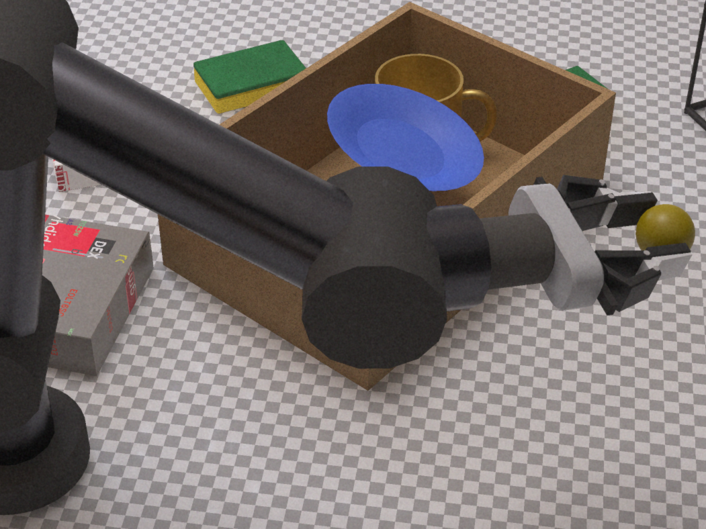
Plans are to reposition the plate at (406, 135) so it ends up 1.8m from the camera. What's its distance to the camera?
1.418m
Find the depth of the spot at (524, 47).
1.705m
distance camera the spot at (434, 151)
1.413m
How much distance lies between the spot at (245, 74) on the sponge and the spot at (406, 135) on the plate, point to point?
0.274m
